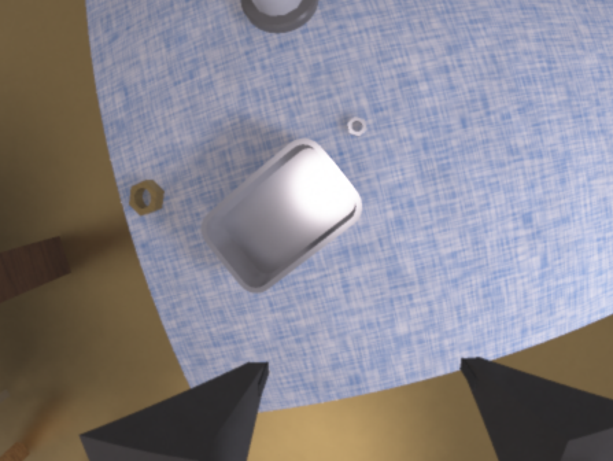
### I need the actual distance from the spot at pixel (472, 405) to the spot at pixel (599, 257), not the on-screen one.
106.3 cm

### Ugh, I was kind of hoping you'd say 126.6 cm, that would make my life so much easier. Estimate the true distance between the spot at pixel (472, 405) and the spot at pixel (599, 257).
106.3 cm

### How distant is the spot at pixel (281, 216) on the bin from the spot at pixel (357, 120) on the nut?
13.7 cm

